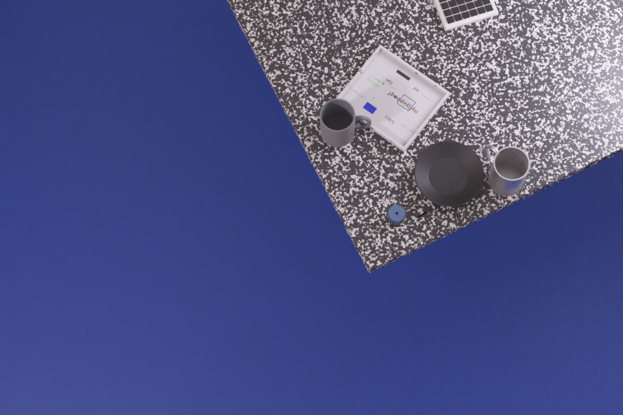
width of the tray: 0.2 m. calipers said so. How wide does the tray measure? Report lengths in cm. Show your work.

Actual size ≈ 20.0 cm (as stated)
So the width is 20.0 cm.
